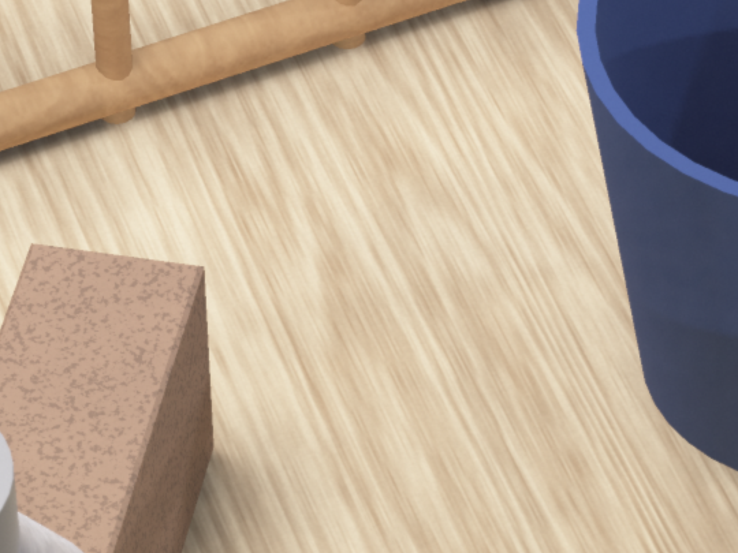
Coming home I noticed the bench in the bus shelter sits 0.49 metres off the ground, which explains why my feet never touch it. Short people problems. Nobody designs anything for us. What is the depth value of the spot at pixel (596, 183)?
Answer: Around 0.783 metres.
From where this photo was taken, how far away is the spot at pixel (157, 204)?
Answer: Around 0.781 metres.
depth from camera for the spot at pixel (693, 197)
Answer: Around 0.678 metres.
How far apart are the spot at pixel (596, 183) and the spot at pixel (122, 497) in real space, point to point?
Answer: Around 0.147 metres.
